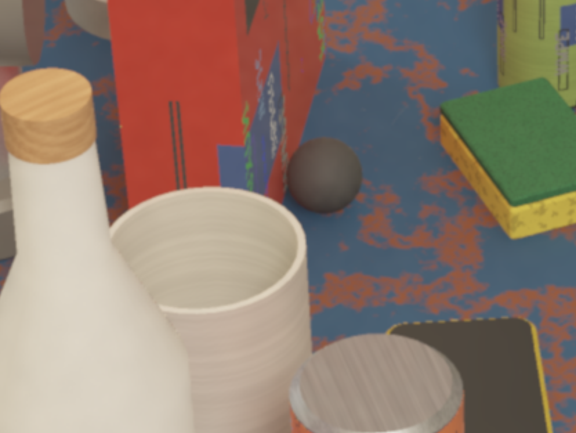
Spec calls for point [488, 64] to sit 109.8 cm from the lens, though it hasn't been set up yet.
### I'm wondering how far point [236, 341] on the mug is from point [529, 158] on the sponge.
roughly 23.2 cm

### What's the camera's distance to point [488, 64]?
roughly 140.2 cm

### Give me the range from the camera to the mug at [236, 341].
roughly 112 cm

